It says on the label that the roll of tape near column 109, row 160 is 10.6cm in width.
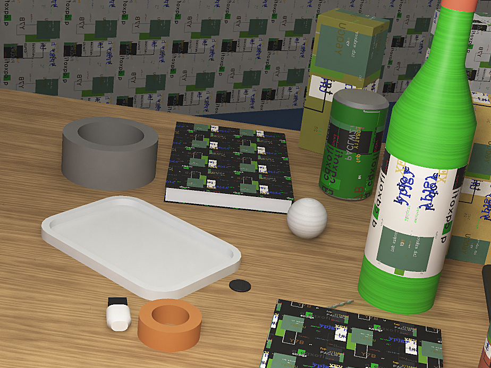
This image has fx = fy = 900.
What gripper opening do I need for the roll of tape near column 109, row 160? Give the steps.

Physical span ~ 10.6 cm (given)
There's nothing to calculate: the width is 10.6 cm.
